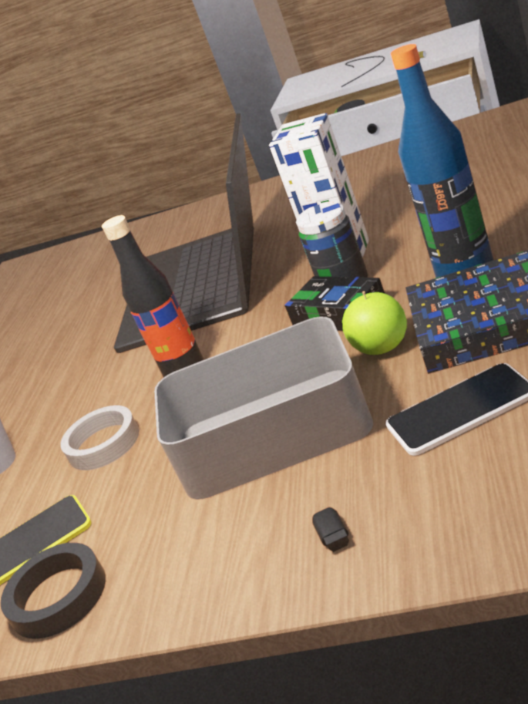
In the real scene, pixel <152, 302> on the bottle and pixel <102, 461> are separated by 20.6 centimetres, point to point.
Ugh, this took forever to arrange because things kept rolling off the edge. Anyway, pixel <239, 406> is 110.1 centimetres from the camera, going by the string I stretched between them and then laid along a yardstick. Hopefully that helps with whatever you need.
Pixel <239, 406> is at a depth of 110.1 centimetres.
